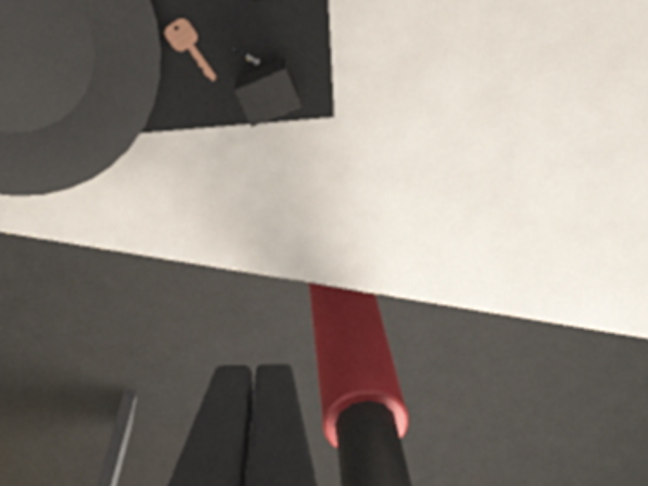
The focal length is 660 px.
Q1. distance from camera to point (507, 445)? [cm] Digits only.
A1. 199

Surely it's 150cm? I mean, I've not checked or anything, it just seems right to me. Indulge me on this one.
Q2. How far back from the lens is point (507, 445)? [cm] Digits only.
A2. 199

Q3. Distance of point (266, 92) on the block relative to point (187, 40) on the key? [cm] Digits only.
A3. 8

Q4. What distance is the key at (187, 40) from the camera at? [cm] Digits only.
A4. 52.2

